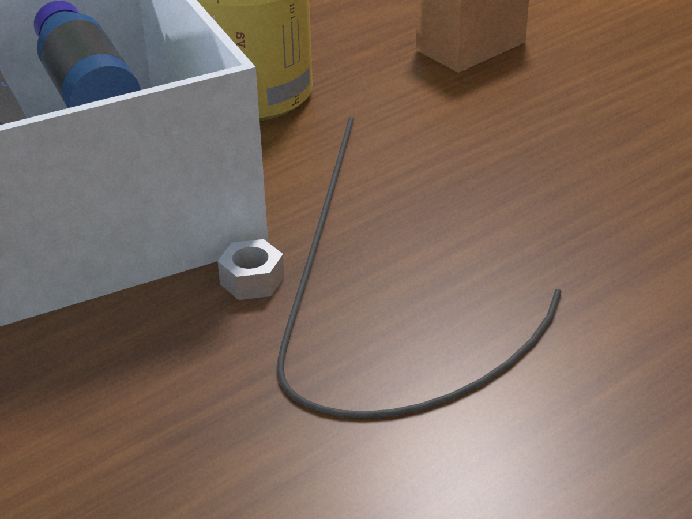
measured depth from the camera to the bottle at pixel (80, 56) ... 742 mm
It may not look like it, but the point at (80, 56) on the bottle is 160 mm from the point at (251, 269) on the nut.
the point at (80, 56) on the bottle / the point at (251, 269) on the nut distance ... 160 mm
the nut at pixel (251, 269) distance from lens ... 734 mm
